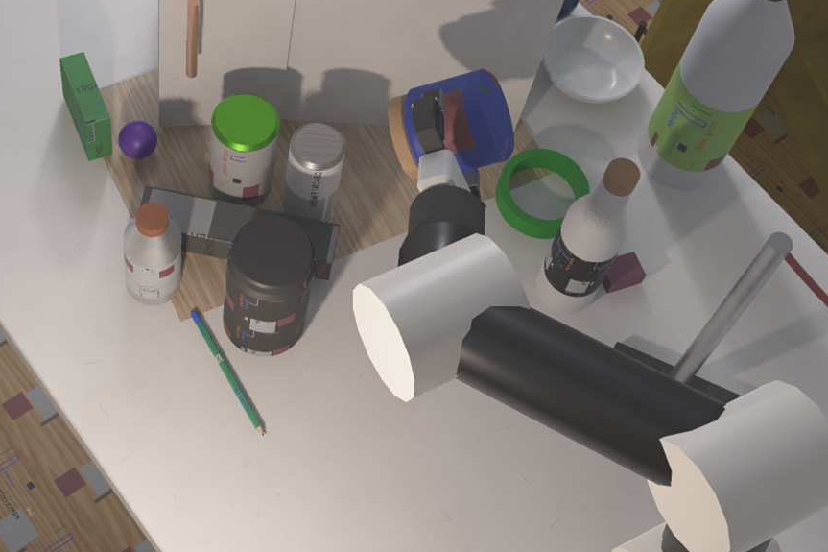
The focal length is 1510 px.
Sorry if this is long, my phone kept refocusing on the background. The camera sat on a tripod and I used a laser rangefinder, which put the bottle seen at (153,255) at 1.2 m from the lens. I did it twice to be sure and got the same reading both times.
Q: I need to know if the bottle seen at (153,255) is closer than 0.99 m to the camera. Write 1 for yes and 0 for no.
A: 0
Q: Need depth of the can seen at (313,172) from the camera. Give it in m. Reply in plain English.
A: 1.23 m from the camera.
